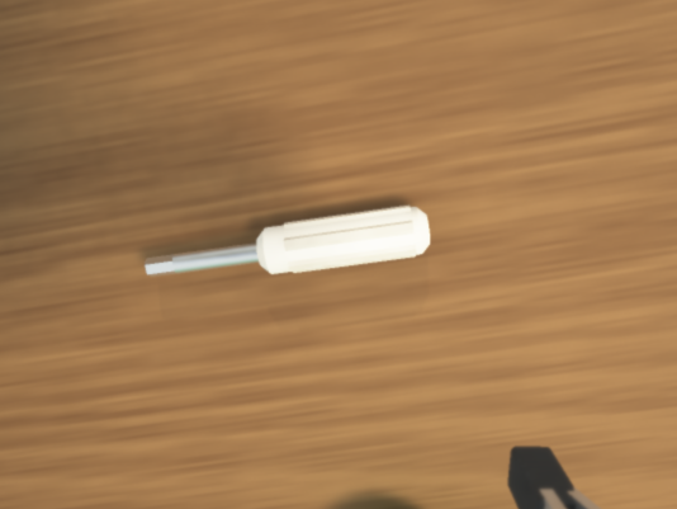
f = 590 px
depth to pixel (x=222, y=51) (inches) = 8
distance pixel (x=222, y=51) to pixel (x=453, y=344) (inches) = 5
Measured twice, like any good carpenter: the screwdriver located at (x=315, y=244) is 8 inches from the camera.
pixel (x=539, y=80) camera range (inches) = 8
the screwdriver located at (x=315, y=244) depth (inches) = 8
